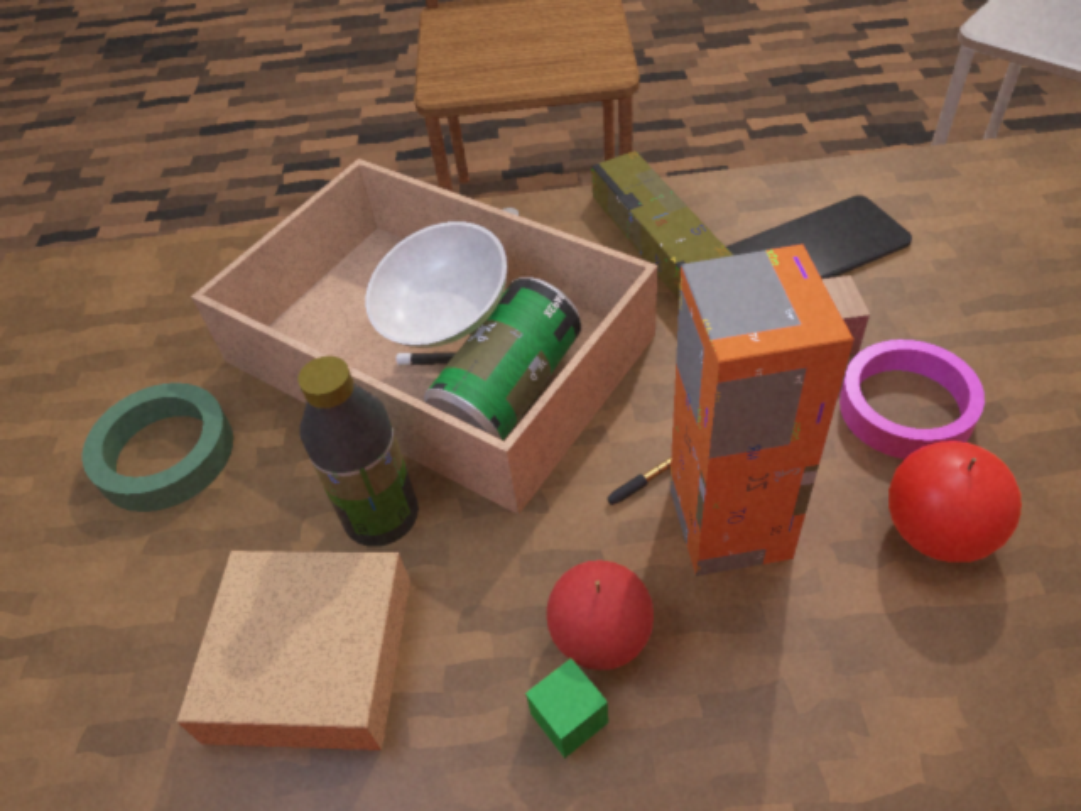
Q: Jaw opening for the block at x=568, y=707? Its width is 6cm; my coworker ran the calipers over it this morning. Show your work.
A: Physical size: about 6.0 cm (given)
So the width is 6.0 cm.
